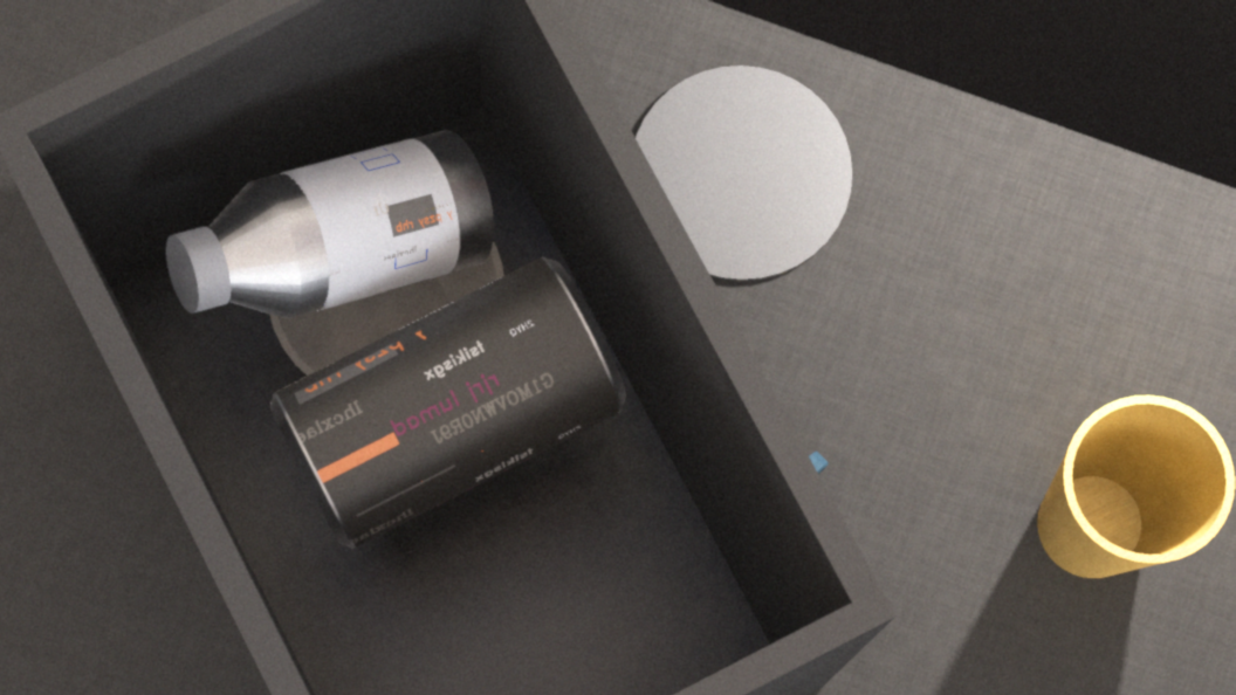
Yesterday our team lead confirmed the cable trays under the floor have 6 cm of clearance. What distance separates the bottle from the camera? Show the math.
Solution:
Physical size ≈ 5.3 cm
Edge pixels: (310, 165), (348, 301)
Apparent size = √((348 − 310)² + (301 − 165)²) = 141 px
Focal length ≈ 2770 px
Distance from the camera = focal length × physical size ÷ apparent size = 2770 × 5.3 ÷ 141 = 104.1 cm
